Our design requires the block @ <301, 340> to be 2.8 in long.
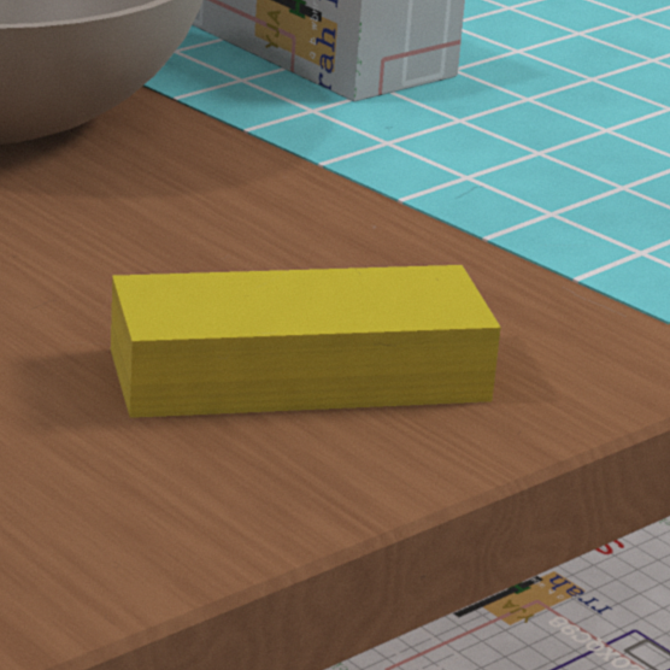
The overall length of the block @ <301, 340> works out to 3.5 in.
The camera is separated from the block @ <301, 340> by 19.9 in.
